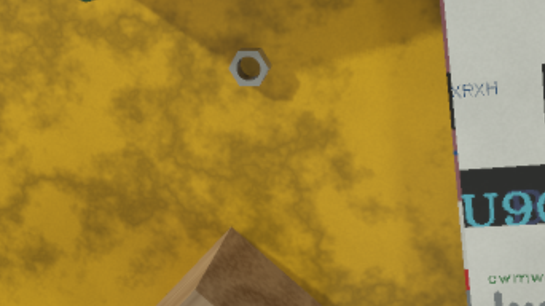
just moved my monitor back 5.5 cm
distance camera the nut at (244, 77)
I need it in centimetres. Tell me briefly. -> The nut at (244, 77) sits 21.7 centimeters from the camera.
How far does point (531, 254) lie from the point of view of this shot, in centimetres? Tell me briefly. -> In camera coordinates, point (531, 254) has a depth of 20.7 centimeters.
